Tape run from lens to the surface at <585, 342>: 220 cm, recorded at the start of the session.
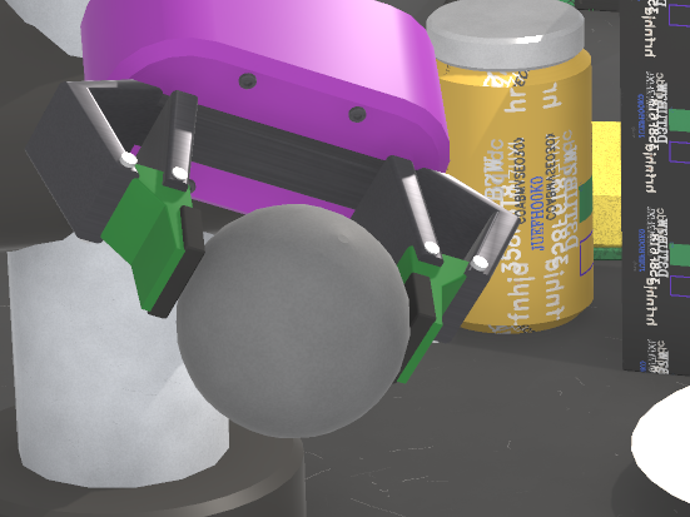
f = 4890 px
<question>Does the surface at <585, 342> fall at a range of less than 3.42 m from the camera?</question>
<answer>Yes</answer>
